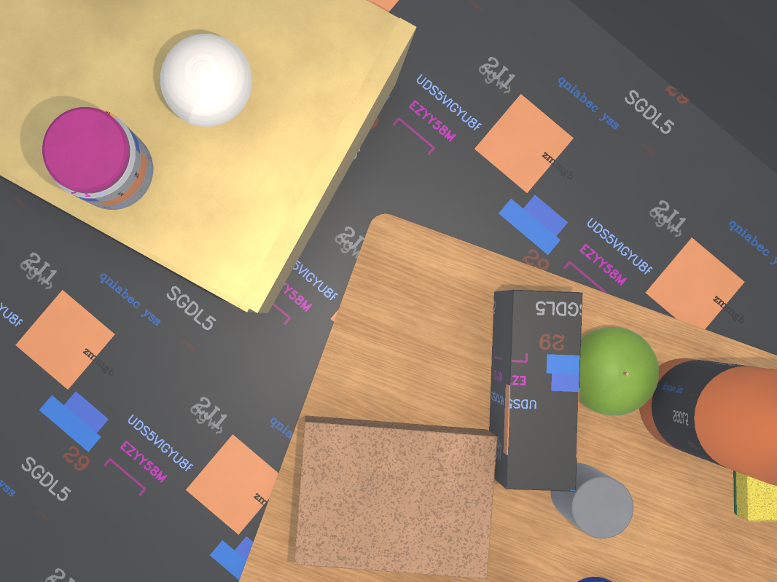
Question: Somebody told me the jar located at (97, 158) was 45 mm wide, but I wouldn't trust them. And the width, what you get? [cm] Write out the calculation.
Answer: Distance from the camera ≈ 75.0 cm
Opposite edges: (65, 190), (128, 127)
Size in the image = √((128 - 65)² + (190 - 127)²) = 89 px
Focal length ≈ 1100 px
Real size = distance from the camera · size in the image / focal length = 75.0 · 89 / 1100 = 6.1 cm
